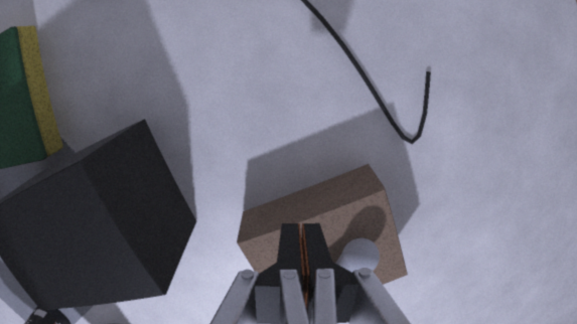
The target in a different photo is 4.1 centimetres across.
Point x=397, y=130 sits 21.8 centimetres from the camera.
